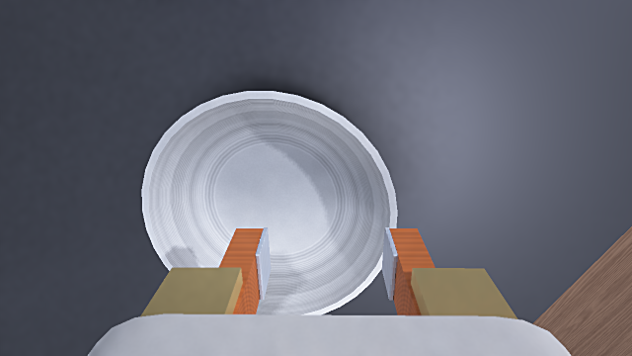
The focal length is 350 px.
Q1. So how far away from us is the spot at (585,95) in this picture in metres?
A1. 0.154 meters

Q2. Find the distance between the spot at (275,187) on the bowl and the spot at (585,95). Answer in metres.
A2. 0.144 meters

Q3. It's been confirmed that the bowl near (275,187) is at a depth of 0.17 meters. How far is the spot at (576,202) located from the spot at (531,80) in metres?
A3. 0.065 meters

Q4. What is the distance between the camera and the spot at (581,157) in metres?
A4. 0.162 meters

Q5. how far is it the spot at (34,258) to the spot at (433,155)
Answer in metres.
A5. 0.221 meters

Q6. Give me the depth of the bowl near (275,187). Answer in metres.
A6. 0.17 meters

